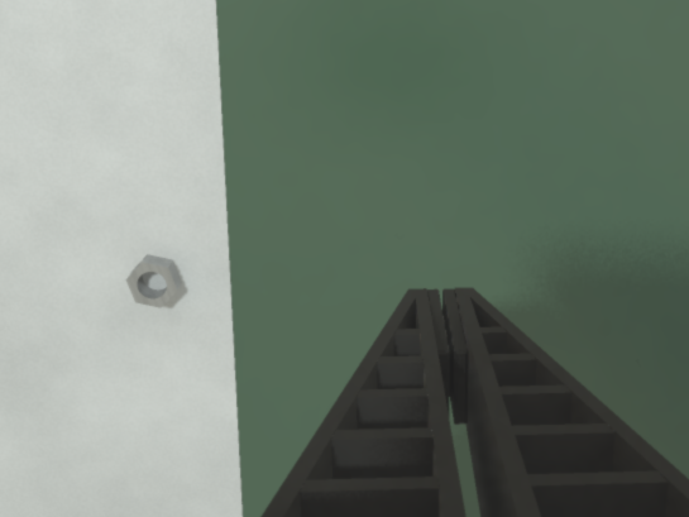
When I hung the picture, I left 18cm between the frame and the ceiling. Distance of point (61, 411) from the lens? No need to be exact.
29cm
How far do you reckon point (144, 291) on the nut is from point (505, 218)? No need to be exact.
11cm
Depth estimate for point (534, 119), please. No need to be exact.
26cm
